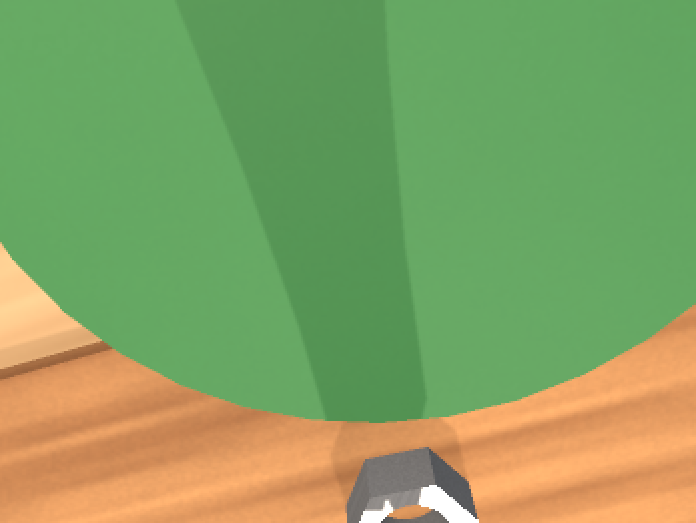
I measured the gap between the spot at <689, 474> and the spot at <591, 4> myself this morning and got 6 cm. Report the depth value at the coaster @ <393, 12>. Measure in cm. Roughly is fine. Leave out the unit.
10

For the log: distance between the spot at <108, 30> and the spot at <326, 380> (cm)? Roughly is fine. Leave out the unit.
4

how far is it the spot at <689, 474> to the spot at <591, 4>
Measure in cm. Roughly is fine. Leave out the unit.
6

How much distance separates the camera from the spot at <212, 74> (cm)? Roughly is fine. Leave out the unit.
10

